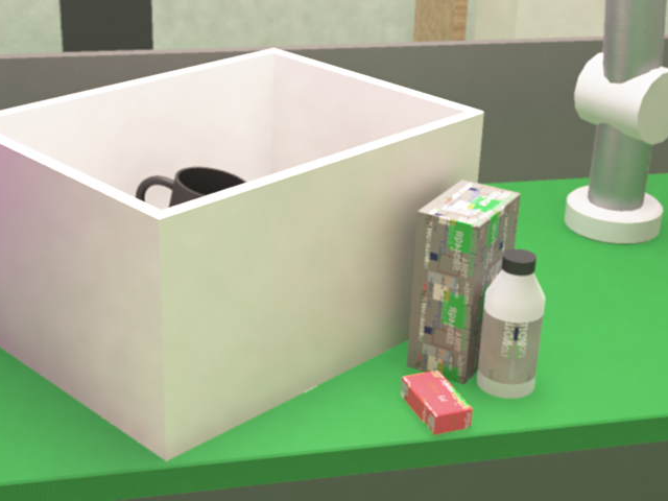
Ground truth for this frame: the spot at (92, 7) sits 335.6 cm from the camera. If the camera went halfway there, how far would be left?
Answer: 167.8 cm
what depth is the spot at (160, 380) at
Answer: about 104.4 cm
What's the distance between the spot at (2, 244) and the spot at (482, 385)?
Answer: about 51 cm
